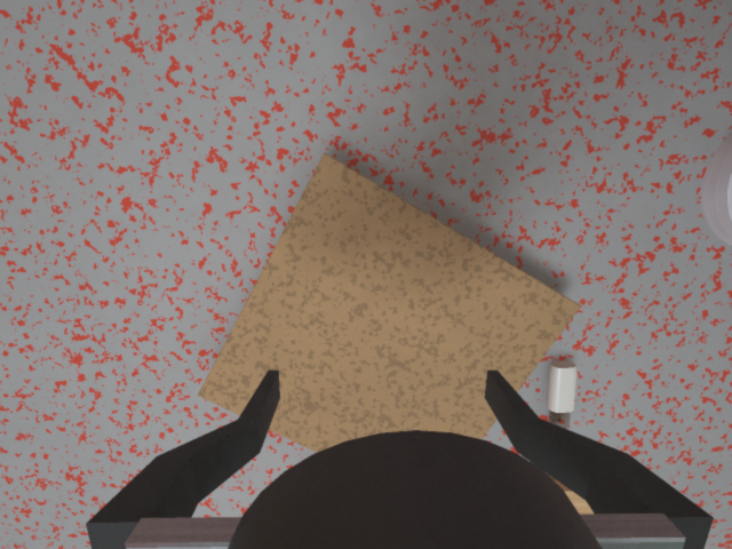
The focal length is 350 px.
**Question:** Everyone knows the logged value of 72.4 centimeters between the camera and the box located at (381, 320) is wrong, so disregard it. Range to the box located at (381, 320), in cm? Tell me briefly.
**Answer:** It's roughly 22.1 cm from the lens.

